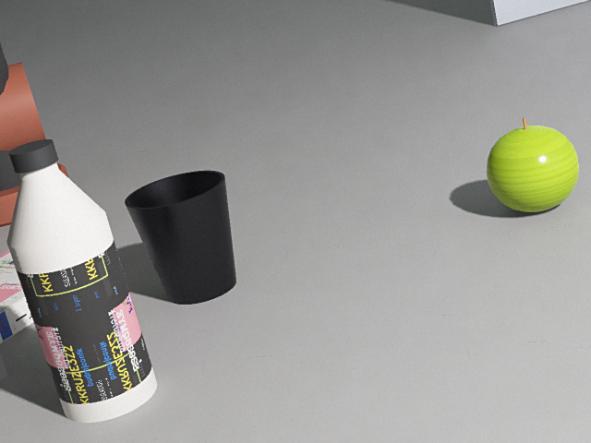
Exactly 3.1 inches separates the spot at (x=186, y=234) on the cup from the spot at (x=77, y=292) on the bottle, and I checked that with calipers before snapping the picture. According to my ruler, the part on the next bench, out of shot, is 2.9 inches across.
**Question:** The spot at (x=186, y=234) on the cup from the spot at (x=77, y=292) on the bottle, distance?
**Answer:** 3.1 inches

